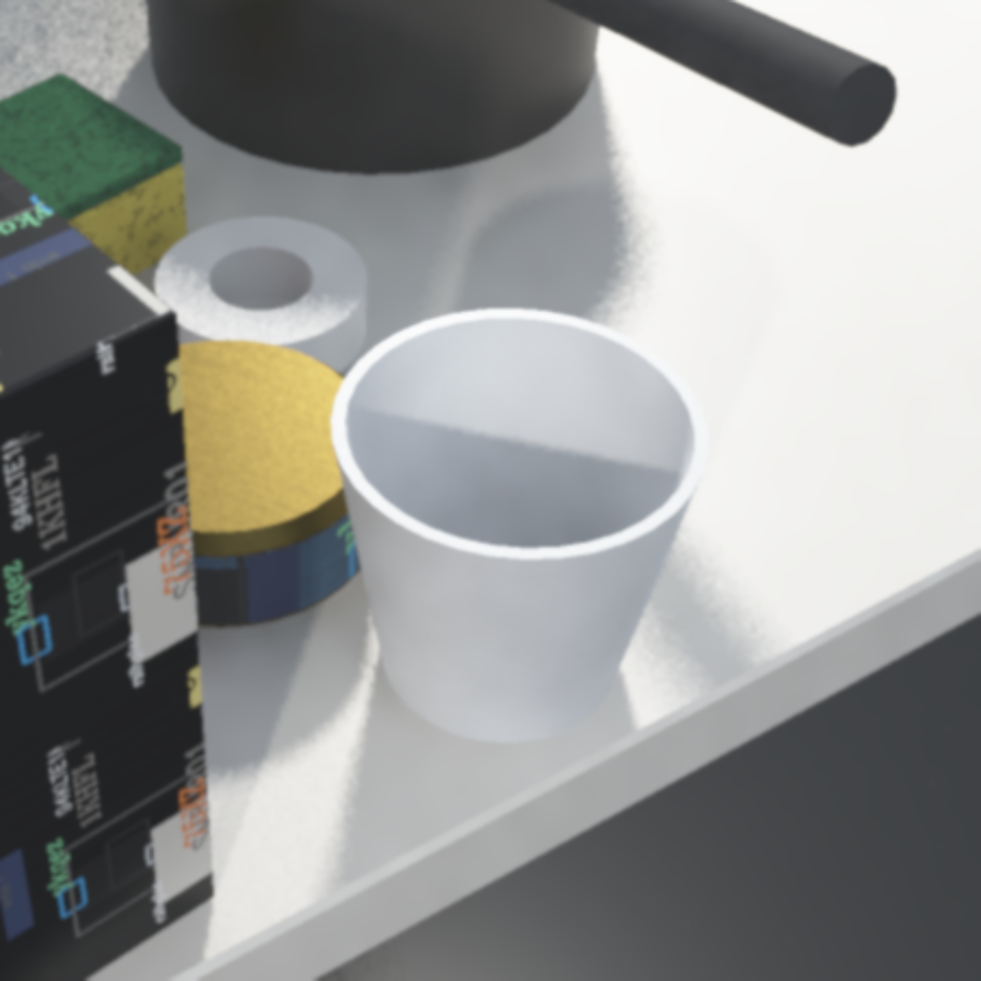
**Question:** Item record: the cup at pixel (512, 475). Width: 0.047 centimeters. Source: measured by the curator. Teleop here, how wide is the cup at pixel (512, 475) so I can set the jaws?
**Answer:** It looks closer to 8 centimeters, so I'd double-check that 0.047 centimeters.

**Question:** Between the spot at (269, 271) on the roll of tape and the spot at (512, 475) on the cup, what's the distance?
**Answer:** 13.7 centimeters.

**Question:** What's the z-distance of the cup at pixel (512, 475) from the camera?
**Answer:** 51.2 centimeters.

